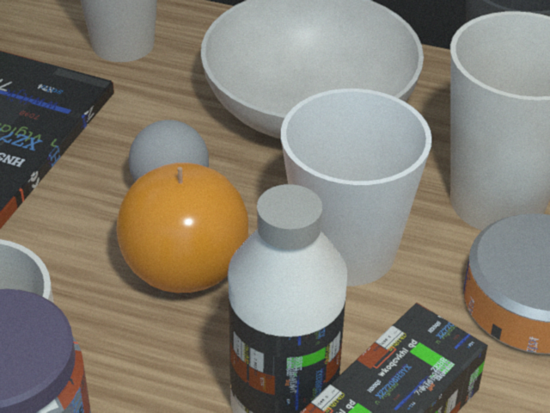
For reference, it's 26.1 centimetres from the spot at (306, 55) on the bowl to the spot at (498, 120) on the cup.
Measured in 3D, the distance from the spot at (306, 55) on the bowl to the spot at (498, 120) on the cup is 26.1 centimetres.
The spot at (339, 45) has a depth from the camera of 100.4 centimetres.
